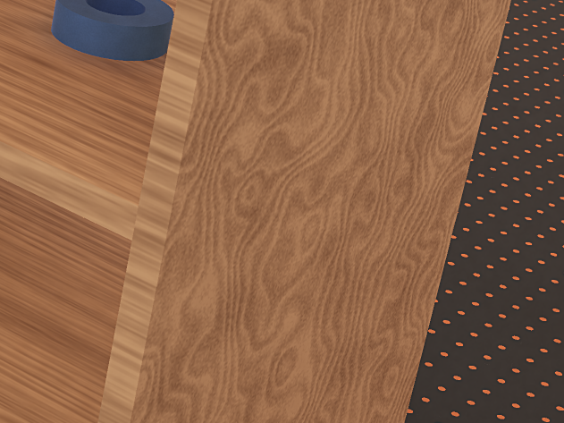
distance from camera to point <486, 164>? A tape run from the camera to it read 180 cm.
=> 180 cm
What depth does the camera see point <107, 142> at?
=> 91.1 cm
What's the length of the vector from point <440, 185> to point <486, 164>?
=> 72.2 cm
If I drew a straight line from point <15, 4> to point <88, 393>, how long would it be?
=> 21.4 cm
